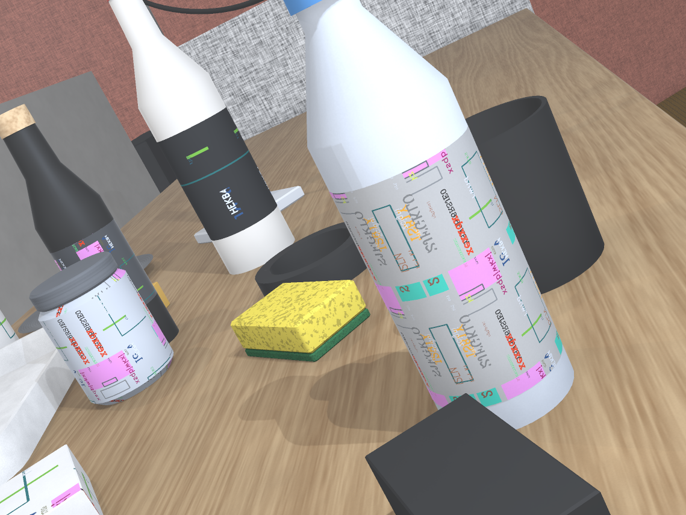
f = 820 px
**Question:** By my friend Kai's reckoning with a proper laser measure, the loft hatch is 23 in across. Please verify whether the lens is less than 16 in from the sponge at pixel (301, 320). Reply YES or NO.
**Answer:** NO.

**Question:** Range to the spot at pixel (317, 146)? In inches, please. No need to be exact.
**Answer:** 13 in.

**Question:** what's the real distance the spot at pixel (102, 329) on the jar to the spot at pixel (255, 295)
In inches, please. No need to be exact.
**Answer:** 6 in.

